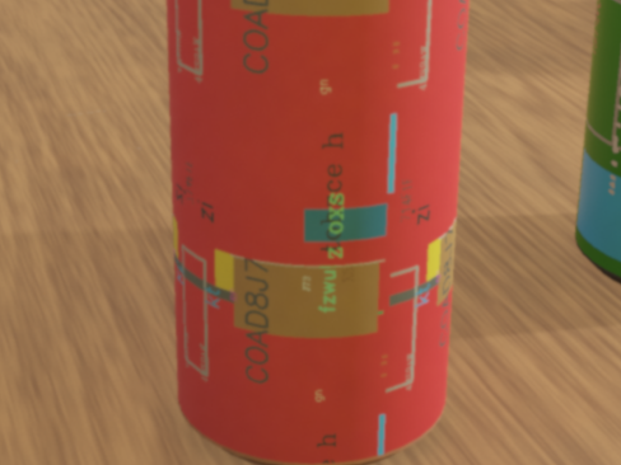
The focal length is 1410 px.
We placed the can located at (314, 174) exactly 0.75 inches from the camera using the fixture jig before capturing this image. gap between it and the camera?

I think there's been a mix-up: it looks like 11.4 inches, not 0.75 inches.

